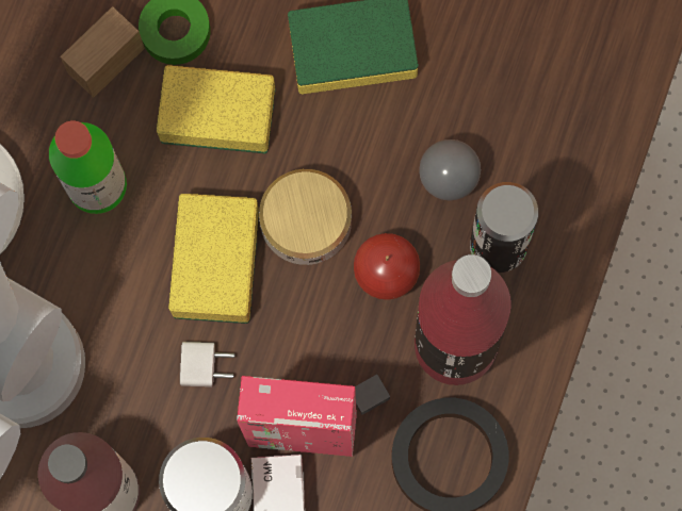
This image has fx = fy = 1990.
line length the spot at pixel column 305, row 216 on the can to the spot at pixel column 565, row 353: 0.3 m
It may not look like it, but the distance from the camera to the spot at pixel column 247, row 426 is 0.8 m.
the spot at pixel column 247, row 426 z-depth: 0.8 m
